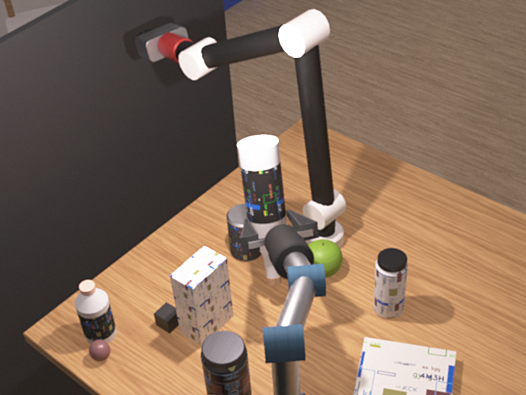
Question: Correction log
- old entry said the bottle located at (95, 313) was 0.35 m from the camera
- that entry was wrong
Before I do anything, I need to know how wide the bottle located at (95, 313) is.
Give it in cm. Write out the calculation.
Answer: Depth ≈ 161.8 cm
Edge pixels: (79, 316), (110, 307)
Size in pixels = sqrt((110 - 79)^2 + (316 - 307)^2) = 32 px
Focal length ≈ 830 px
True size = depth * size in pixels / focal length = 161.8 * 32 / 830 = 6.2 cm
